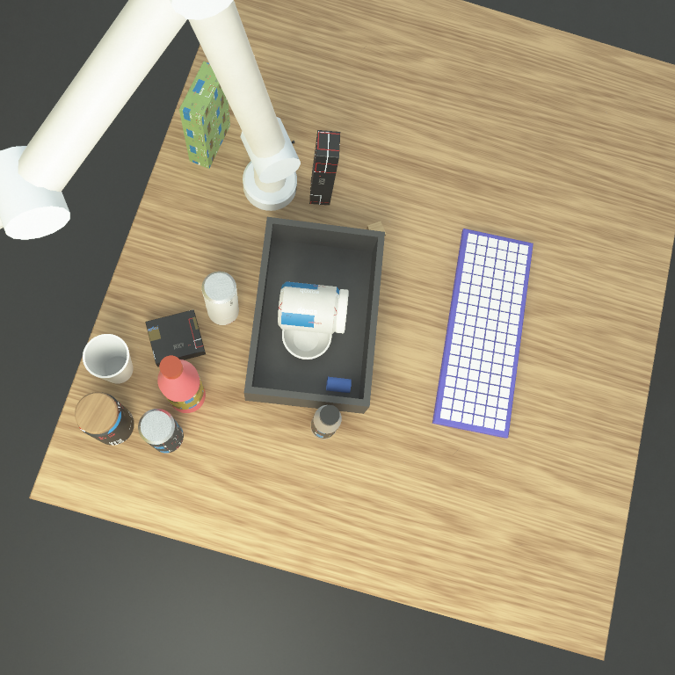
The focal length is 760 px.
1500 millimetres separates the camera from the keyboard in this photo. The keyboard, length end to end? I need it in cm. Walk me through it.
Distance = 150.0 cm, as given
Endpoints: (470, 430), (500, 237)
Size in the image = √((500 − 470)² + (430 − 237)²) = 195 px
True size = distance × size in the image / focal length = 150.0 × 195 / 760 = 38.5 cm
